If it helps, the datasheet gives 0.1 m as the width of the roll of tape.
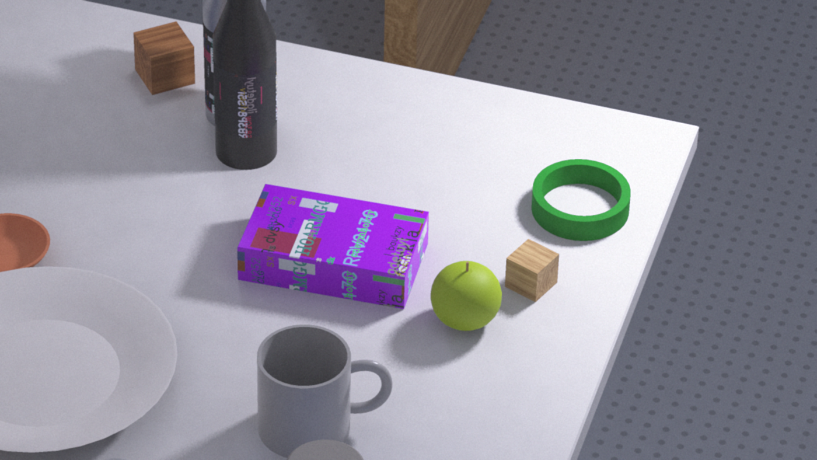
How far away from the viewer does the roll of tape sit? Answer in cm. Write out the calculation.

Real size ≈ 10.0 cm (your figure)
Endpoints: (532, 197), (629, 202)
Size in the image = √((629 - 532)² + (202 - 197)²) = 97 px
Focal length ≈ 3070 px
Depth = focal length · real size / size in the image = 3070 · 10.0 / 97 = 316.5 cm
